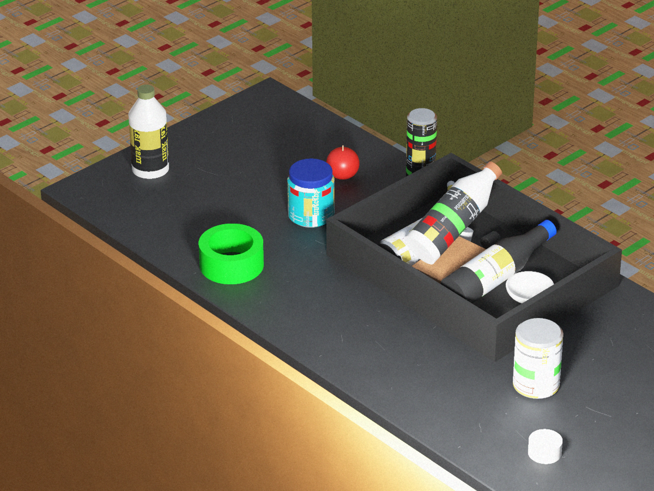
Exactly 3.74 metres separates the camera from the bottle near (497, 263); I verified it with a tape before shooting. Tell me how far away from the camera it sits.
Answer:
3.74 metres
